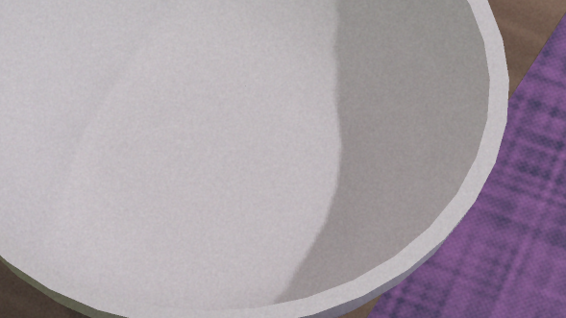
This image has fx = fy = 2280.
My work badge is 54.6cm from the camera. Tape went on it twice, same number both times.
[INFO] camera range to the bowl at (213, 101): 38.3cm
